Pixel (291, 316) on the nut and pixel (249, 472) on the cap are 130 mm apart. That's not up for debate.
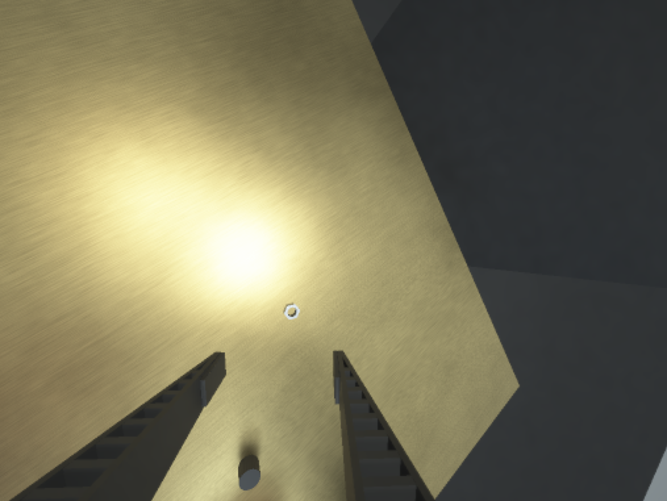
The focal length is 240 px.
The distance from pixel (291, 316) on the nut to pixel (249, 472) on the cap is 130 mm.
